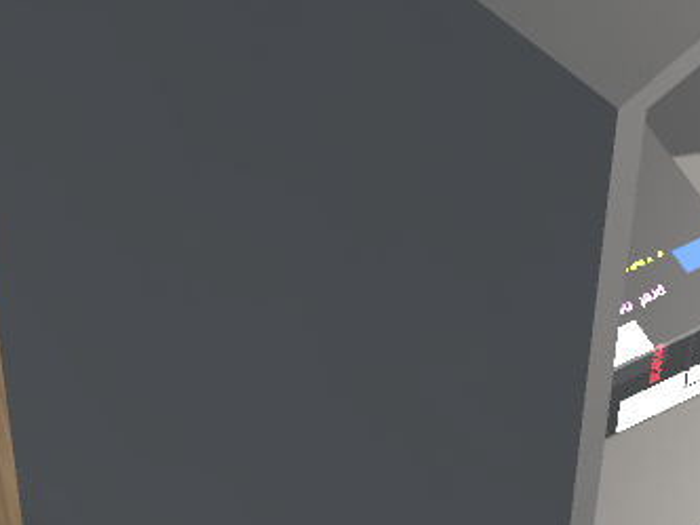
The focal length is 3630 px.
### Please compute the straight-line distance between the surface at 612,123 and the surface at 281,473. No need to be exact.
11 in.

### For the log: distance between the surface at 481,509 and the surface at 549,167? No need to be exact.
7 in.

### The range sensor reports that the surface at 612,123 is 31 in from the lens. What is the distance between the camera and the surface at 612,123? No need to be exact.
31 in.

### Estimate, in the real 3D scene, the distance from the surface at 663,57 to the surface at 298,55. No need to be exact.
5 in.

